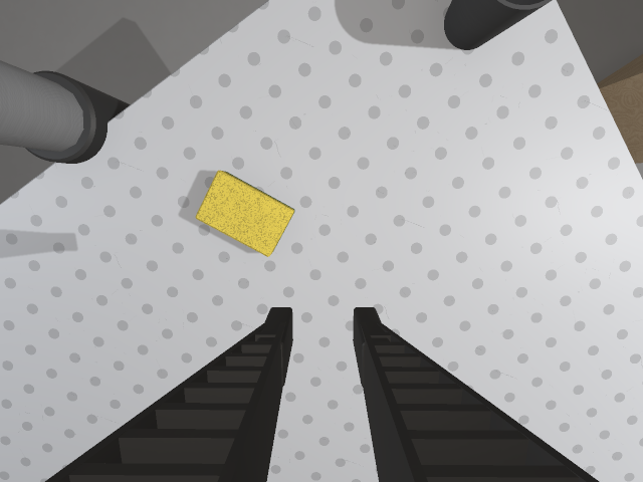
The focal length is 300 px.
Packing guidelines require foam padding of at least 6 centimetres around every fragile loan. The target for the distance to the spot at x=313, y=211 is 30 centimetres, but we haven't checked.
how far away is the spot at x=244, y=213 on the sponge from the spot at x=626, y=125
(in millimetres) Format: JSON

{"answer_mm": 1449}

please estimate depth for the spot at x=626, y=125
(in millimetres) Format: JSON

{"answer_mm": 1072}

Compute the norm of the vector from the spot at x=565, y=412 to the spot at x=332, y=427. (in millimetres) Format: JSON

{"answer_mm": 299}

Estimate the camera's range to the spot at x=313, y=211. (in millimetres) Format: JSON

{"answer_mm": 341}

